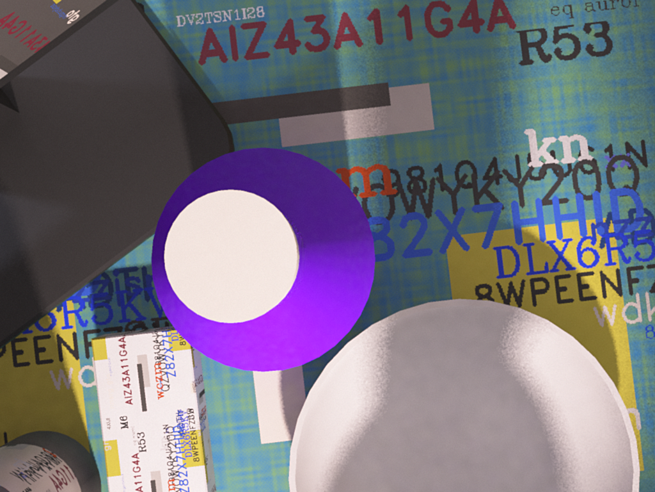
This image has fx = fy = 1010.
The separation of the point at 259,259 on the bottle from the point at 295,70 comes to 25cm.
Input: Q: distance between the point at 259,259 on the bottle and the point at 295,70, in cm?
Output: I get 25 centimetres.
